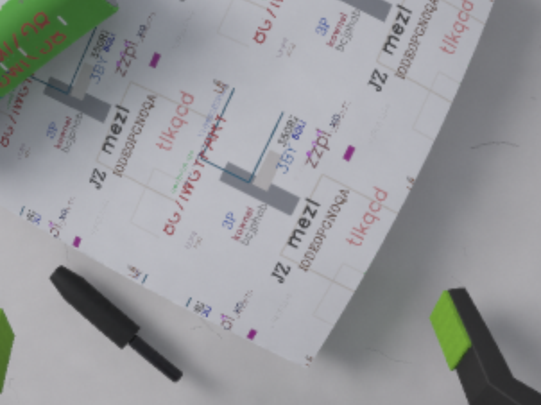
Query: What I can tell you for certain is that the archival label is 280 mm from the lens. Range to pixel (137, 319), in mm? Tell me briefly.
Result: Pixel (137, 319) is at a depth of 135 mm.
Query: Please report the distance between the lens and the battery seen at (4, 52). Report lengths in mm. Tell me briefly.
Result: The distance between the lens and the battery seen at (4, 52) is 96 mm.
